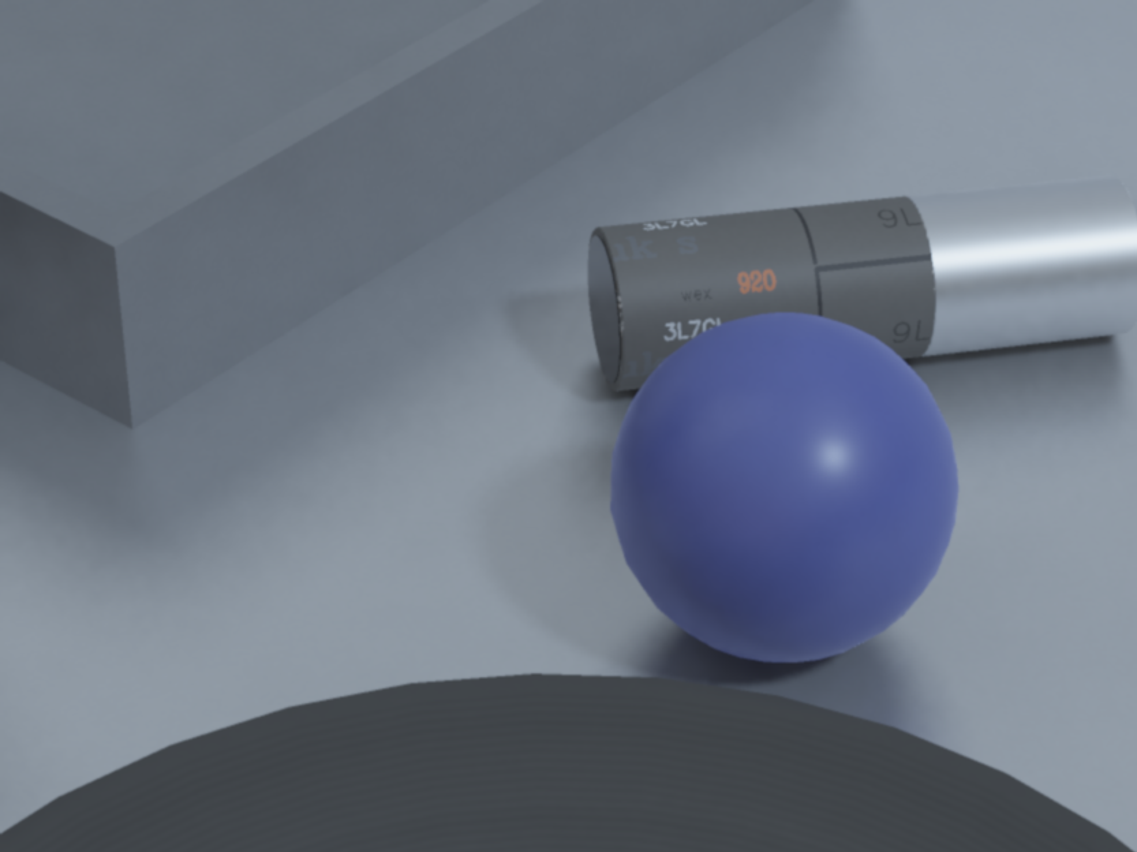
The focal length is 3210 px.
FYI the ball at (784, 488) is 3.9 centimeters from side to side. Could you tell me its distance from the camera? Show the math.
Actual span = 3.9 cm (given)
Edge pixels: (610, 487), (957, 487)
Apparent span = 957 - 610 = 347 px
Depth = focal length · actual span / apparent span = 3210 · 3.9 / 347 = 36.1 cm
